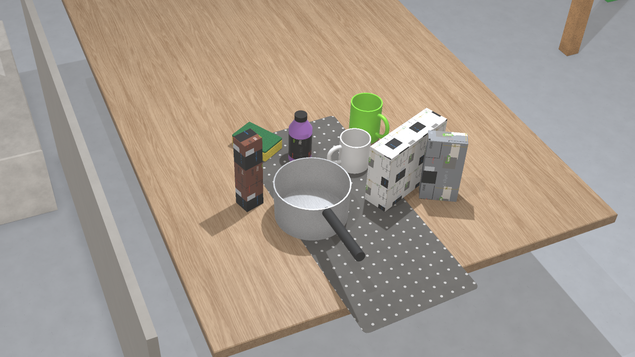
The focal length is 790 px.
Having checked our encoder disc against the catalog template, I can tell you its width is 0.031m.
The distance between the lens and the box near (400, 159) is 1.73m.
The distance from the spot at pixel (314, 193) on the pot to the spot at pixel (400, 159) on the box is 0.23m.
